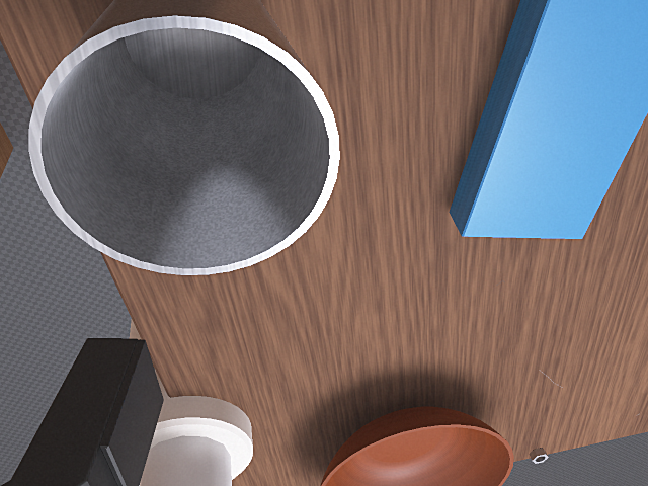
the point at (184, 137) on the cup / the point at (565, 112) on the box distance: 0.172 meters
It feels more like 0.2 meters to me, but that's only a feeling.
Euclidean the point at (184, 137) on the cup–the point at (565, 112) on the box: 0.172 meters
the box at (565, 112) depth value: 0.284 meters
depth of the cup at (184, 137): 0.253 meters
